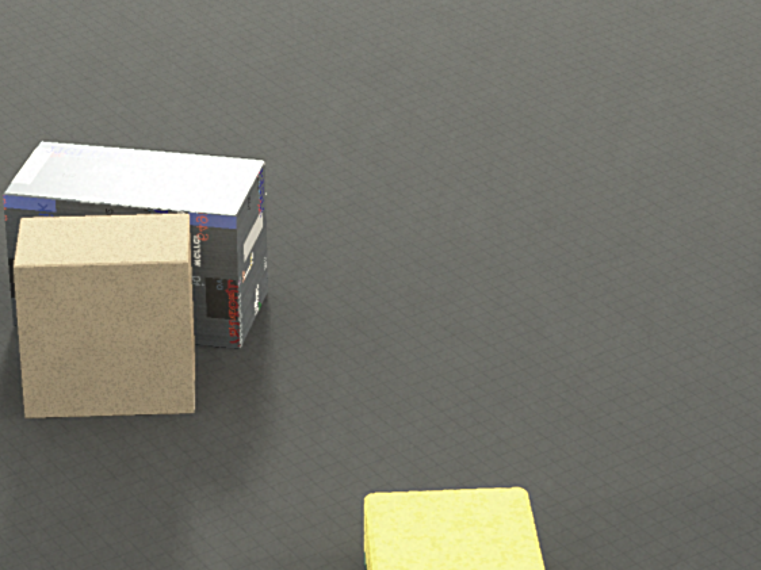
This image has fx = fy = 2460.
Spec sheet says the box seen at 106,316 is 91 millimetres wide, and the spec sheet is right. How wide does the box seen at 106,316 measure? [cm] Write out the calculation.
Actual size: about 9.1 cm (your figure)
Answer: 9.1 cm
